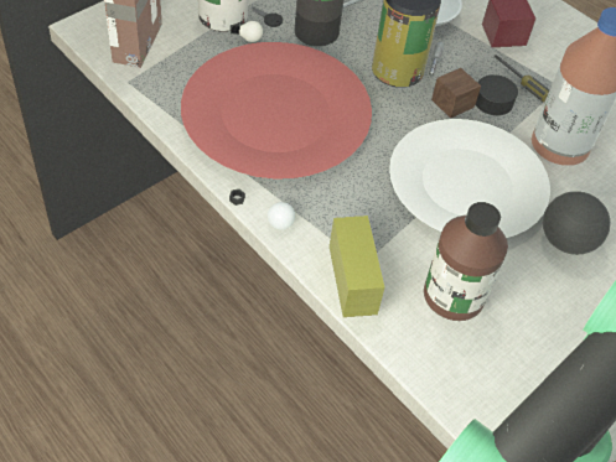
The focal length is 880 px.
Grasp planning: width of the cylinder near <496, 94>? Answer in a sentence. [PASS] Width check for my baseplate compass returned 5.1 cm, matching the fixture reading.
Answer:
The span of the cylinder near <496, 94> from edge to edge is 4.4 cm.
